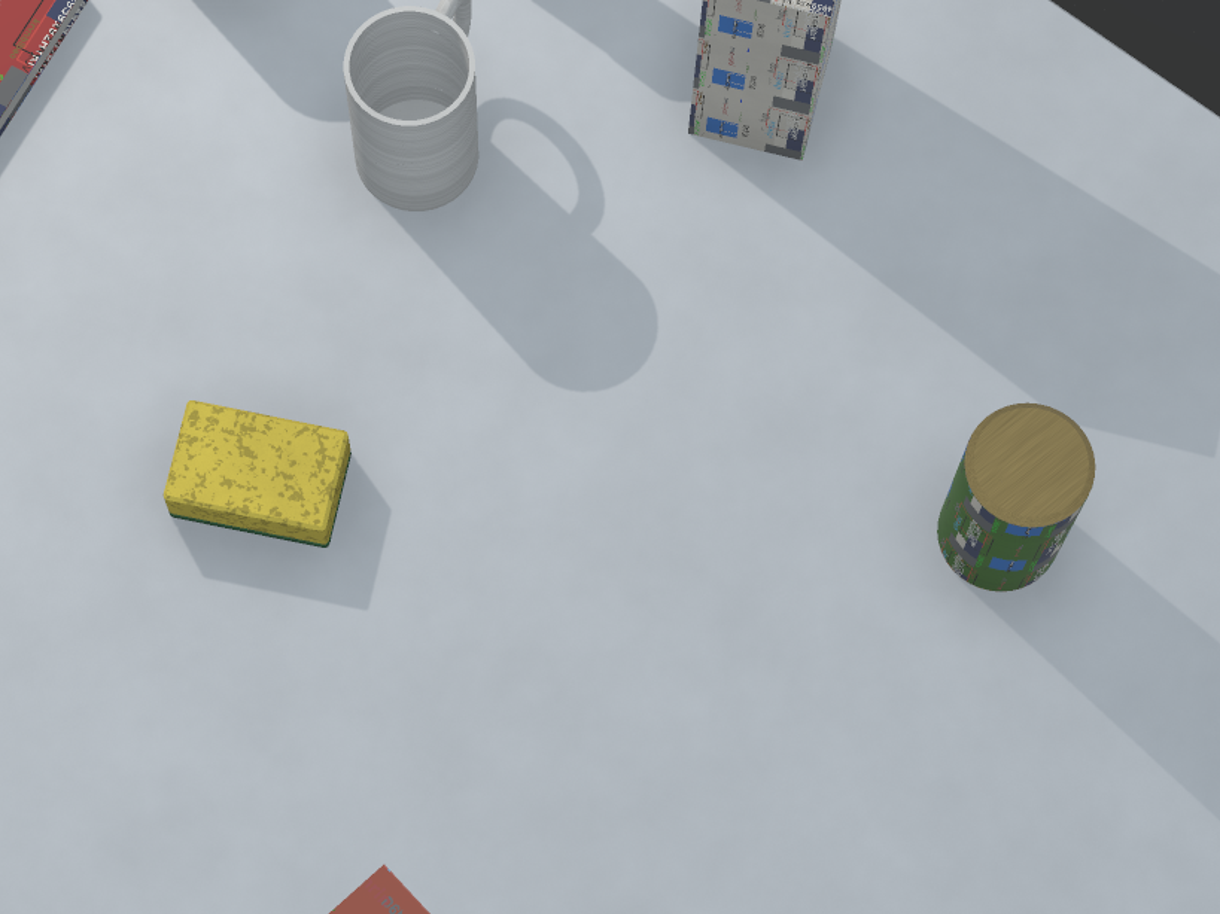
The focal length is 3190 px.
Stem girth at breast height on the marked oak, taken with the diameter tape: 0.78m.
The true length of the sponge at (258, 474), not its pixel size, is 0.09m.
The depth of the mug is 1.76m.
